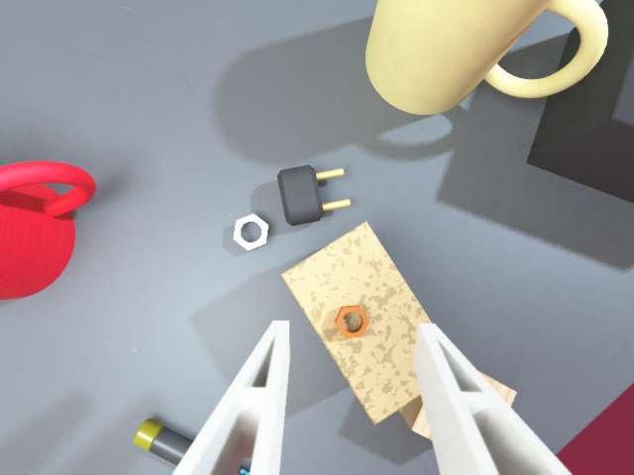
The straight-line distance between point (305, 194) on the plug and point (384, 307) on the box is 82 mm.
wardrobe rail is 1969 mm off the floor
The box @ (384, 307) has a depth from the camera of 176 mm.
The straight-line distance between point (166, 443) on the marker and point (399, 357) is 142 mm.
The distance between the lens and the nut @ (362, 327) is 168 mm.
